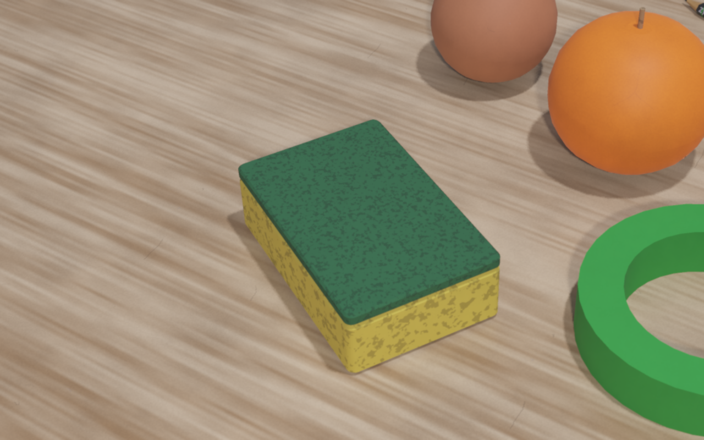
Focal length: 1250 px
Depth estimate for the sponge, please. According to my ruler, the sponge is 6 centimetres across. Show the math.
Actual size = 6.0 cm, as given
Opposite edges: (293, 291), (440, 189)
Apparent size = sqrt((440 - 293)^2 + (291 - 189)^2) = 179 px
Distance = focal length * actual size / apparent size = 1250 * 6.0 / 179 = 41.9 cm
